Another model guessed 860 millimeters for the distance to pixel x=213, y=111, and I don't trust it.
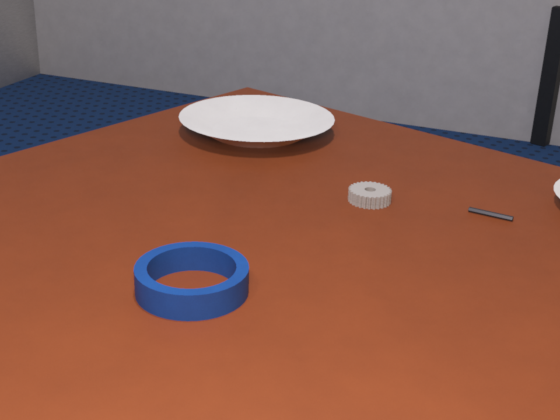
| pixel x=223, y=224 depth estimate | 824 millimeters |
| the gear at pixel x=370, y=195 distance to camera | 871 millimeters |
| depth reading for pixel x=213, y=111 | 1139 millimeters |
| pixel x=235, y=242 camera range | 788 millimeters |
